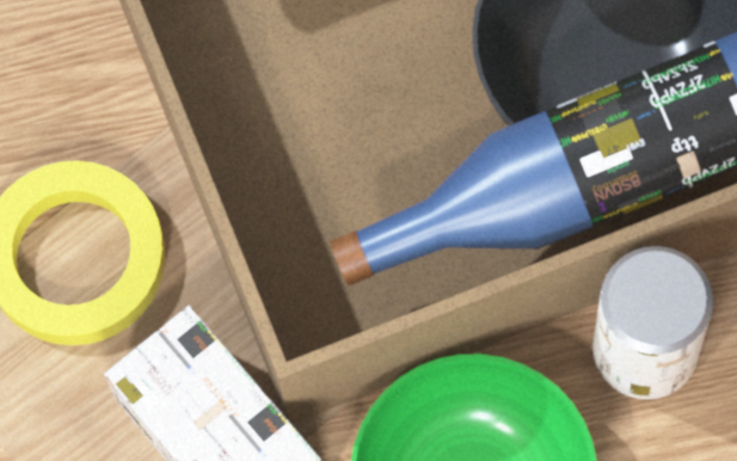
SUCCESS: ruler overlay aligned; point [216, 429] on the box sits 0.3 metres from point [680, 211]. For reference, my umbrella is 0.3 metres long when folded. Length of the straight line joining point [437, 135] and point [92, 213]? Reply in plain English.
Straight line: 0.2 metres.
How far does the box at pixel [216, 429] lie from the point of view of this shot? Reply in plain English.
1.8 metres.
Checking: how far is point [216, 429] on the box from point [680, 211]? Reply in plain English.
The answer is 0.3 metres.
